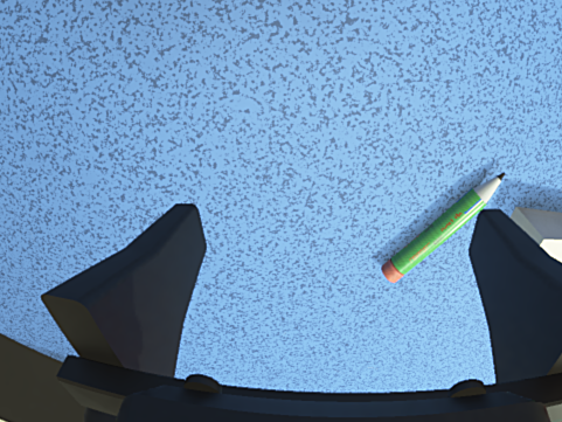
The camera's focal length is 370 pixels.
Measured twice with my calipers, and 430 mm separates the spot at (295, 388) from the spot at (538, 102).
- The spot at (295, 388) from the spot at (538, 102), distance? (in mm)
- 430 mm
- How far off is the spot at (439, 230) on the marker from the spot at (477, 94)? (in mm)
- approx. 113 mm
